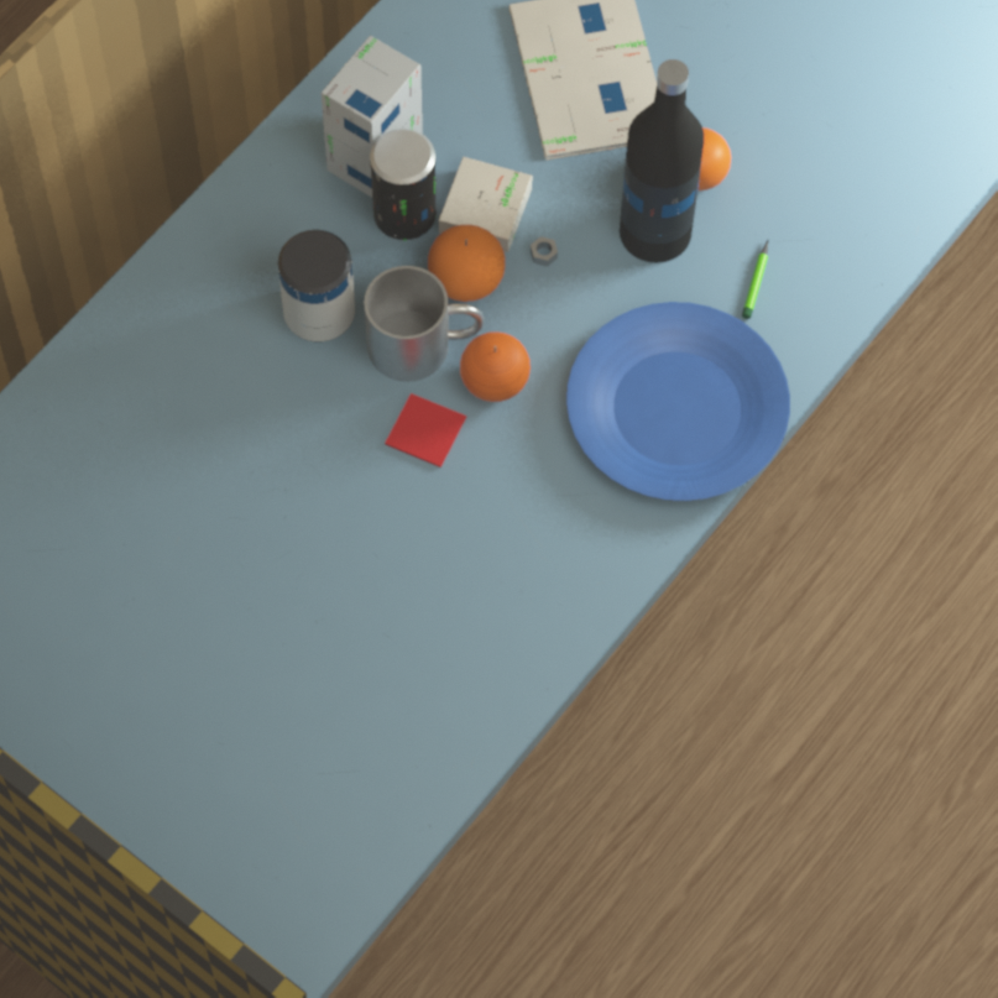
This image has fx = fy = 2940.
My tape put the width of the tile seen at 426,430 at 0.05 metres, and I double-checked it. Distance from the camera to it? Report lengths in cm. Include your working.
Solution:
Real size ~ 5.0 cm (your figure)
Opposite edges: (396, 418), (452, 441)
Apparent size = sqrt((452 - 396)**2 + (441 - 418)**2) = 61 px
Depth = focal length * real size / apparent size = 2940 * 5.0 / 61 = 241.0 cm
